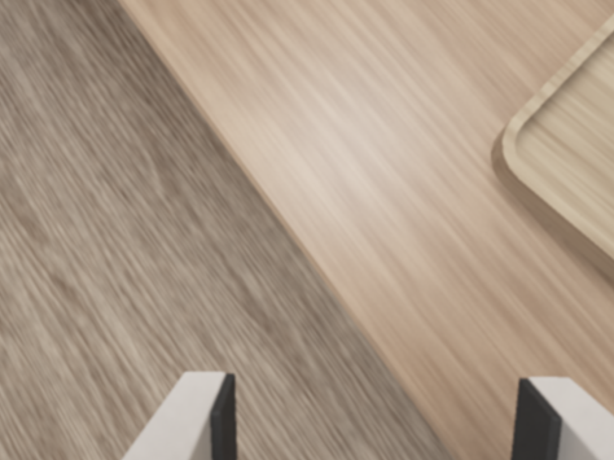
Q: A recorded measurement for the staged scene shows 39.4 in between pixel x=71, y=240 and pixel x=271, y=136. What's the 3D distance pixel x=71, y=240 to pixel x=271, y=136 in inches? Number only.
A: 39.4
